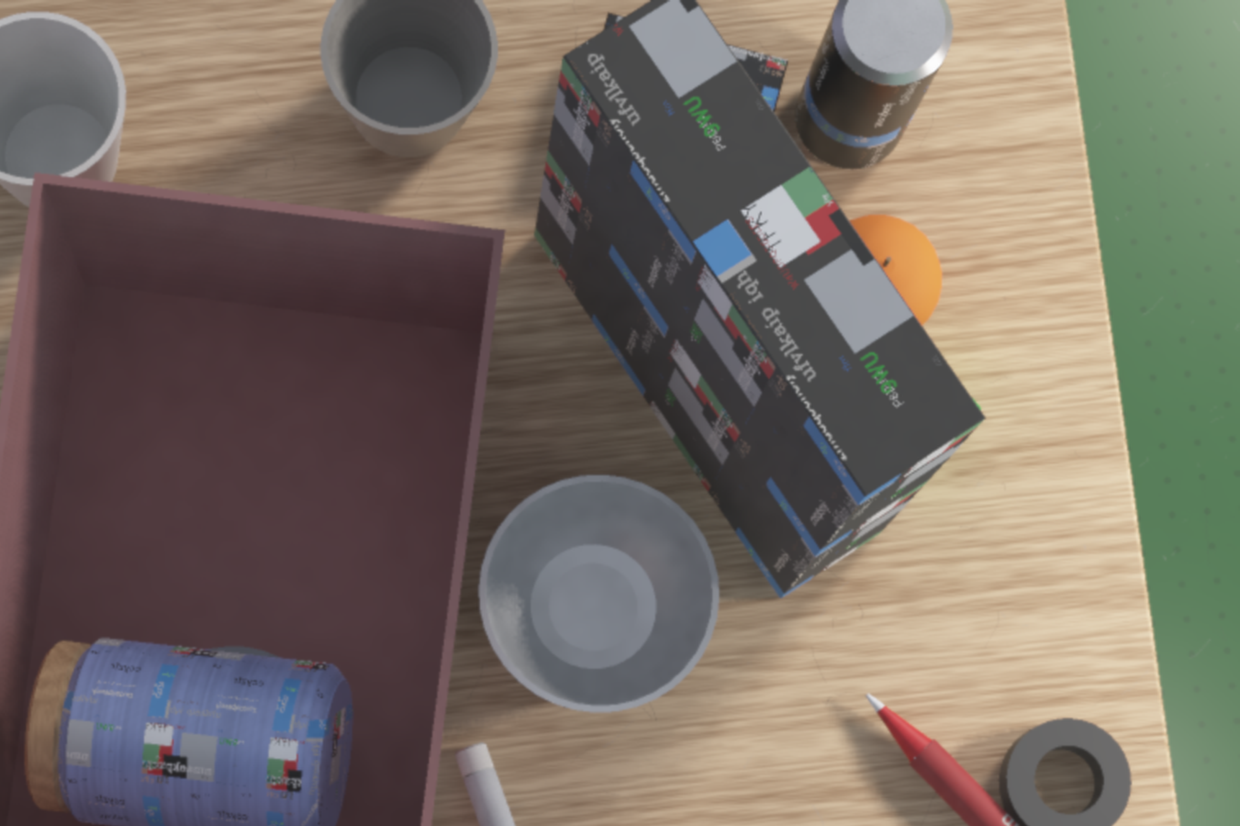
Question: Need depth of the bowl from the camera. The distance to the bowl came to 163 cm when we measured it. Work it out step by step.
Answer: Depth ≈ 163.0 cm (from the question)
No estimate is needed, so the answer is 163.0 cm.
